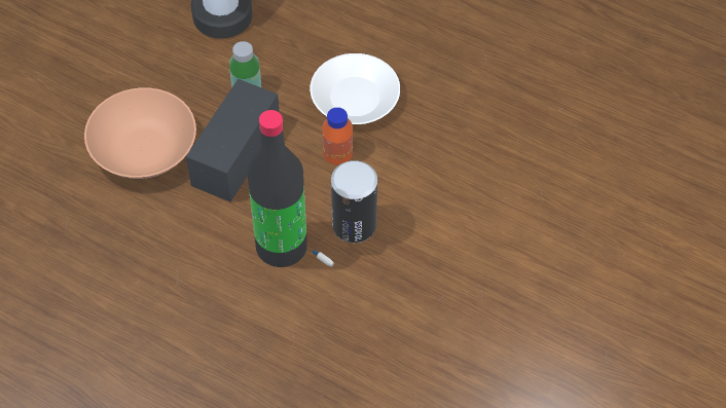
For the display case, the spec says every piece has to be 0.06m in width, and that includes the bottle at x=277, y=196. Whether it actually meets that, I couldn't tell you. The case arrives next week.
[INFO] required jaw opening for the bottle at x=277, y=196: 0.07m
